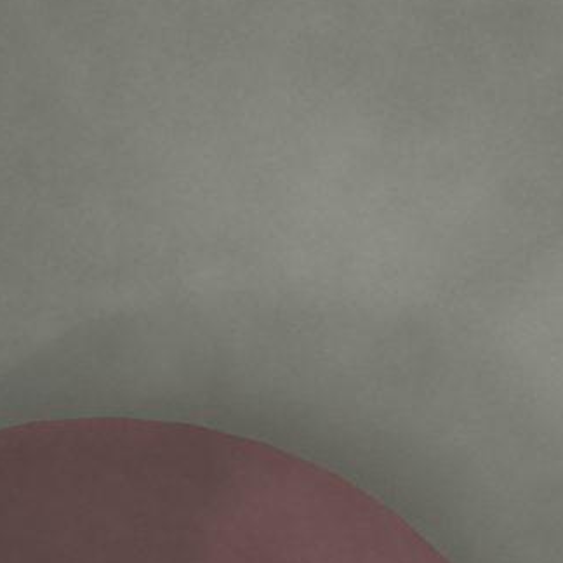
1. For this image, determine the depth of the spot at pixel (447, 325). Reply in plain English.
Approximately 14.1 cm.
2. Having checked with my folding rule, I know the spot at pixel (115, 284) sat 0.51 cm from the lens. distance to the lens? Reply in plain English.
About 14.7 cm, going by the photo. Is 0.51 cm a typo?
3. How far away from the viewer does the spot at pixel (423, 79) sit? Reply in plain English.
Somewhere near 13.1 cm.
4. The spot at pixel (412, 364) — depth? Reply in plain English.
Somewhere near 14.4 cm.
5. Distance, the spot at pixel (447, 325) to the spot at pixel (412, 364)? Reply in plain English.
Estimated: 1.2 cm.
